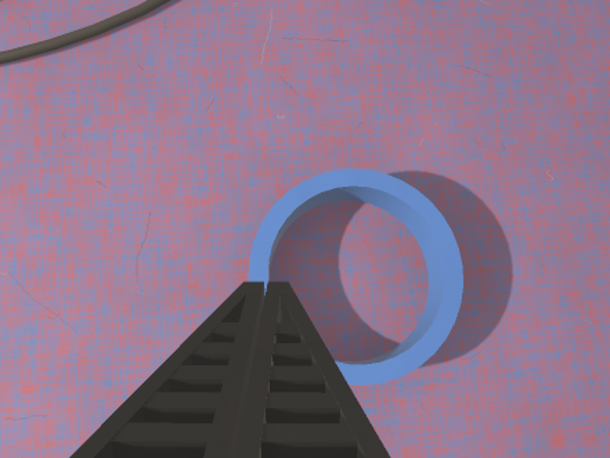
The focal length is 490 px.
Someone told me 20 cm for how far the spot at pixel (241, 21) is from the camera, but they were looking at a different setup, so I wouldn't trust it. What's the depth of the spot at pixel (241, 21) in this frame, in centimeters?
25.7 centimeters

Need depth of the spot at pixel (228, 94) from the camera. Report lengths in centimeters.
24.8 centimeters

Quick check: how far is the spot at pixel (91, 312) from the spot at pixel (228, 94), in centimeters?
12.2 centimeters

